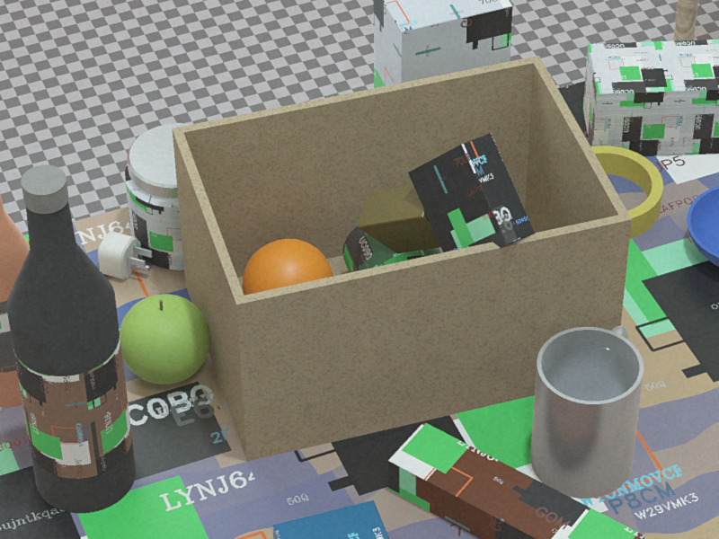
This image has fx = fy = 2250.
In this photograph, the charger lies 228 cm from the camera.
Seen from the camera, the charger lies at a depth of 228 cm.
